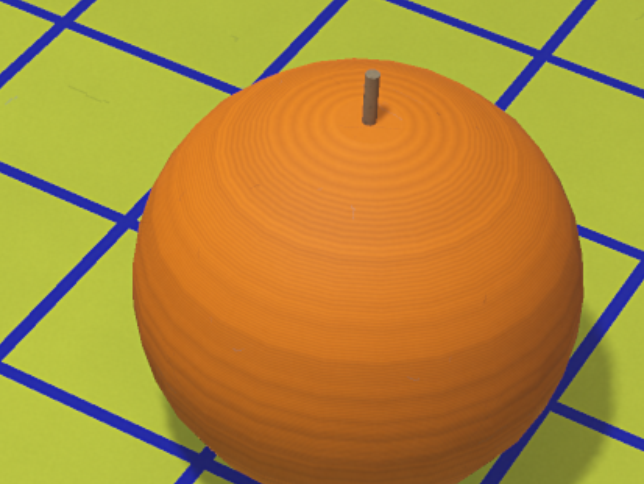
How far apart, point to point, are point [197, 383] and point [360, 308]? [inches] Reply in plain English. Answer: Between point [197, 383] and point [360, 308], the distance is 1.4 in.
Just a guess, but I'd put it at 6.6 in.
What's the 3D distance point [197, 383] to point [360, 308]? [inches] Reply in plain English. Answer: In the real scene, point [197, 383] and point [360, 308] are separated by 1.4 in, point to point.
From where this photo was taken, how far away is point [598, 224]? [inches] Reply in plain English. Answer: Seen from the camera, point [598, 224] lies at a depth of 20.5 in.
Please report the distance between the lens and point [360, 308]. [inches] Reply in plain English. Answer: Seen from the camera, point [360, 308] lies at a depth of 16.3 in.
